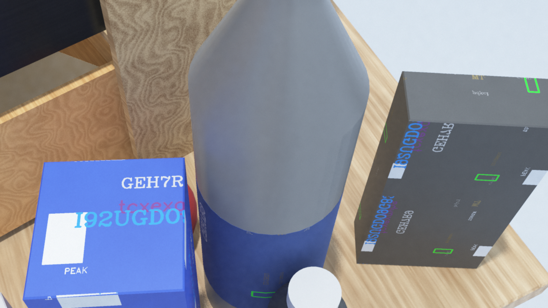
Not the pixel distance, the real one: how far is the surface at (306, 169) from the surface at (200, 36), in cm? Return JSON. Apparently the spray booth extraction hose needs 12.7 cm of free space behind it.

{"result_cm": 20.1}

